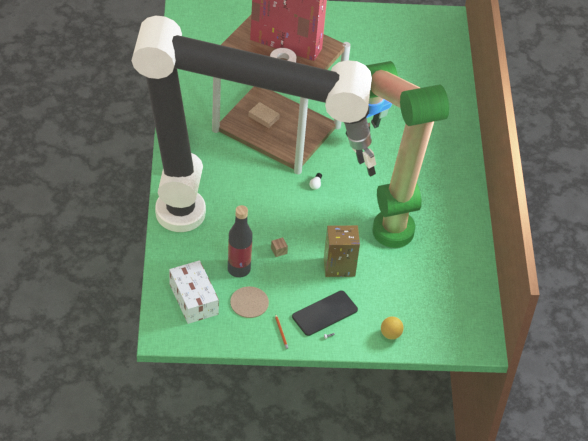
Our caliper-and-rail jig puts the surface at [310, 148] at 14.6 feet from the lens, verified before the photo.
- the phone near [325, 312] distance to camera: 13.3 feet
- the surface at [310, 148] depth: 14.6 feet
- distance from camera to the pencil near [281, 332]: 13.2 feet
